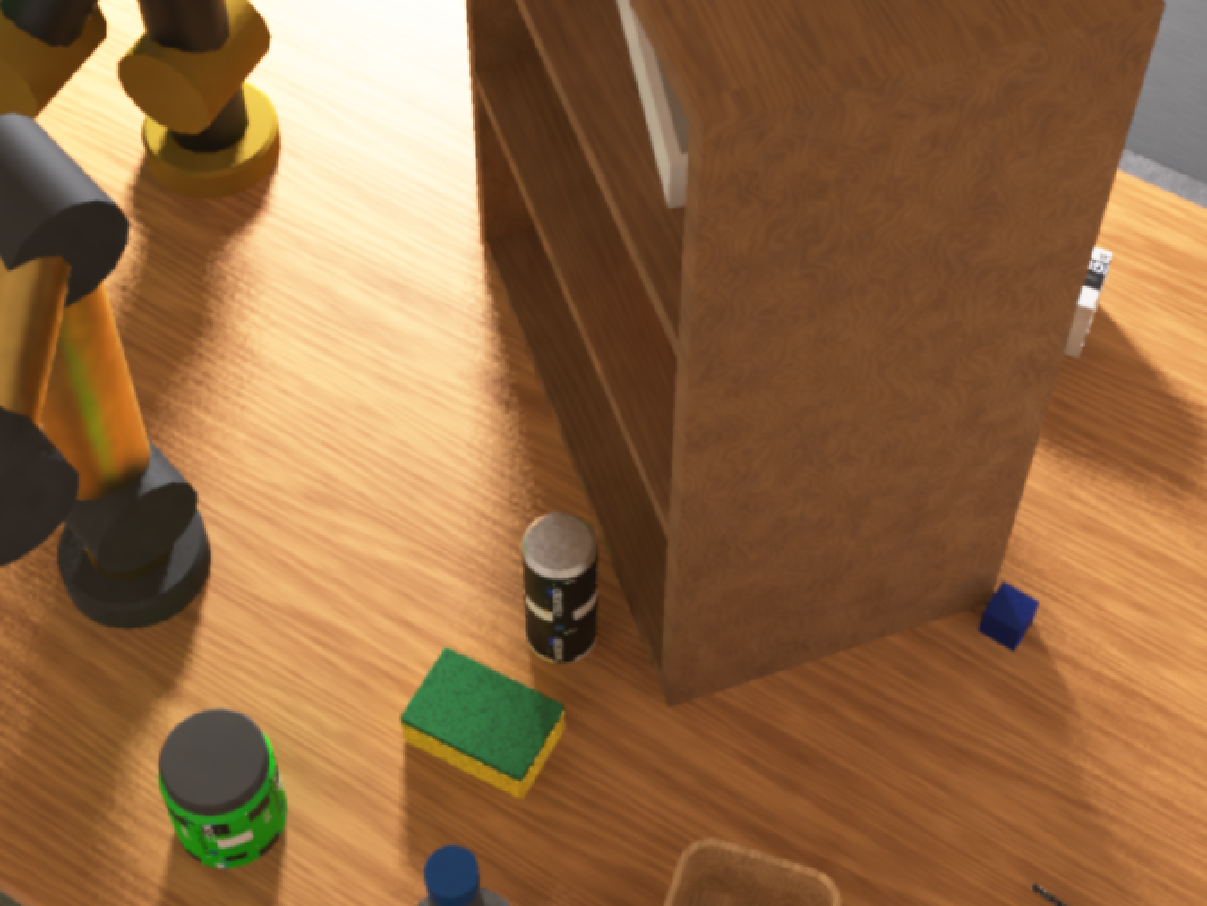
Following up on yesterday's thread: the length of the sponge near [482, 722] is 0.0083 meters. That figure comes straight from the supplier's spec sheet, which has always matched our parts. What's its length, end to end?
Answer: It looks closer to 0.11 meters, so I'd double-check that 0.0083 meters.
